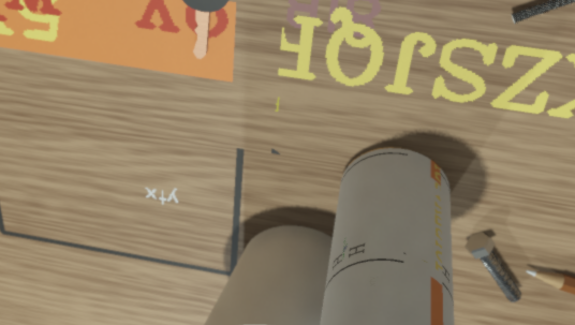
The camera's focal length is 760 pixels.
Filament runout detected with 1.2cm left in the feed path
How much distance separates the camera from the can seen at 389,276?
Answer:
29.8cm
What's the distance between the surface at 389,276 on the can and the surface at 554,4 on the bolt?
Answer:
12.6cm
